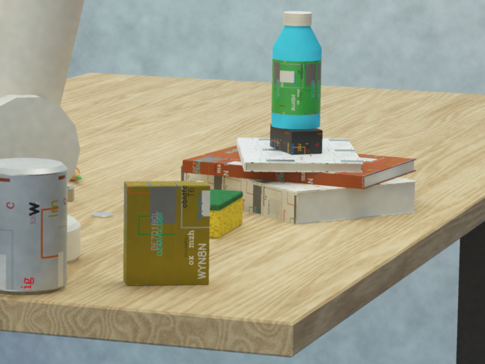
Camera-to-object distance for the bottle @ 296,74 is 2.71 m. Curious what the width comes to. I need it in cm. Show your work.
Depth = 271.0 cm (as stated)
Opposite edges: (272, 69), (321, 70)
Size in the image = sqrt((321 - 272)**2 + (70 - 69)**2) = 49 px
Focal length ~ 2420 px
Actual size = depth * size in the image / focal length = 271.0 * 49 / 2420 = 5.5 cm
